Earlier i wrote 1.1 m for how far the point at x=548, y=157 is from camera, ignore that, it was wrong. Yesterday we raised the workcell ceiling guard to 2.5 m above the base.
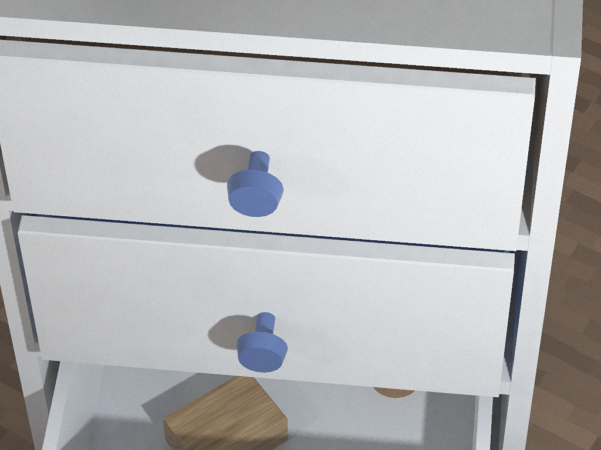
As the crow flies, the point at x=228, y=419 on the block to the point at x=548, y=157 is 0.36 m.
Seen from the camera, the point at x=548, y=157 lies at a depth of 1.04 m.
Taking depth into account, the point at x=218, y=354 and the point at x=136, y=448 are 0.17 m apart.
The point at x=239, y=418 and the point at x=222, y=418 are 0.01 m apart.
